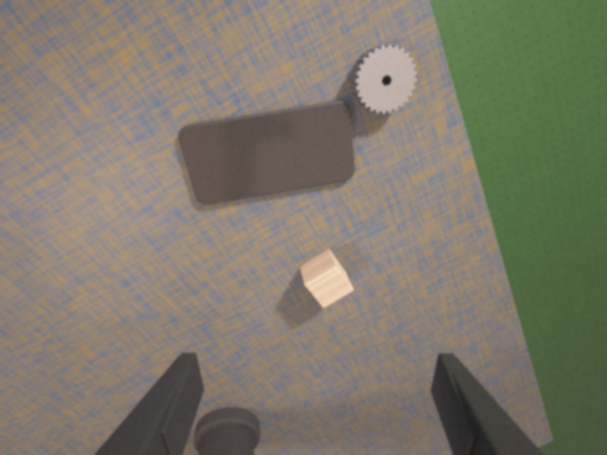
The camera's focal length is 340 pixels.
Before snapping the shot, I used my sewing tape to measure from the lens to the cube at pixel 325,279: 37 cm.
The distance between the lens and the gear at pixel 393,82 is 31 cm.
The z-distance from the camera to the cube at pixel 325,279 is 37 cm.
